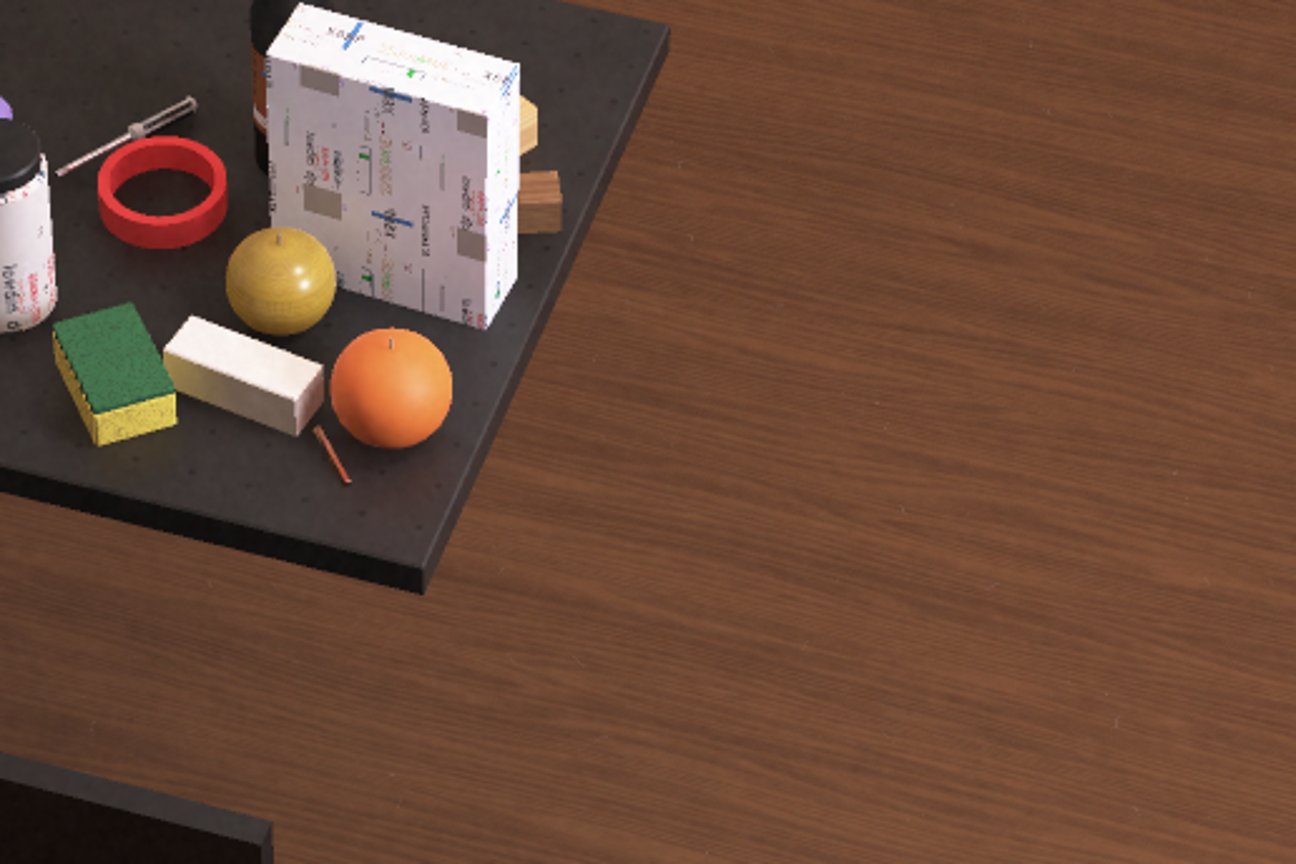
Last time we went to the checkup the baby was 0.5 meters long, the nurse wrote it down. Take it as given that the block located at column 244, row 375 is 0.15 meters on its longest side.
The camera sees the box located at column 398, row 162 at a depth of 4.63 meters.
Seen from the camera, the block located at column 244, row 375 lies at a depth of 4.62 meters.
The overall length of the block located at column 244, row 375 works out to 0.15 meters.
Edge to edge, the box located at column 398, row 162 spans 0.23 meters.
